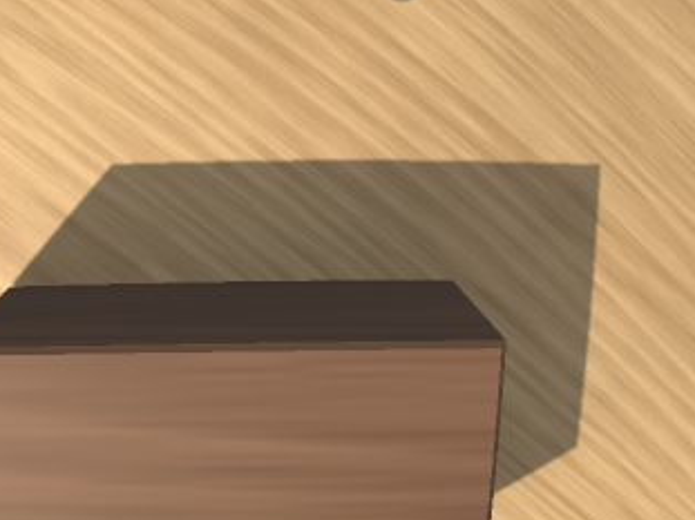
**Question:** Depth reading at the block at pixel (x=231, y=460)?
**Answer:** 15.5cm, roughly.

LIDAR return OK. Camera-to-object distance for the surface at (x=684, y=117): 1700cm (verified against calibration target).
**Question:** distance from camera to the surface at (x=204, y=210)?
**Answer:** Looks like 19.2cm.

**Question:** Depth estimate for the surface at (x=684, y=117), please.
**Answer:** 1700cm can't be right. It looks like about 19.8cm.

